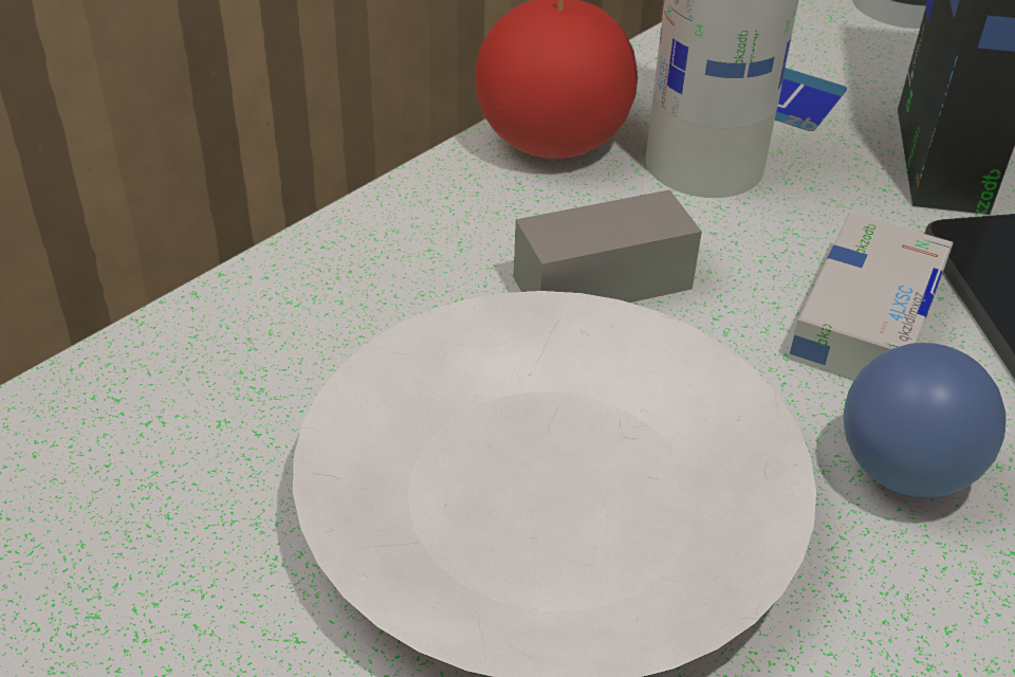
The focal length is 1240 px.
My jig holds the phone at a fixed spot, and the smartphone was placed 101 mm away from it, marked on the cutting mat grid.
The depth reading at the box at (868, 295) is 515 mm.
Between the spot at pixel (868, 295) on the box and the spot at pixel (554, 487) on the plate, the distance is 162 mm.
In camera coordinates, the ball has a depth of 428 mm.
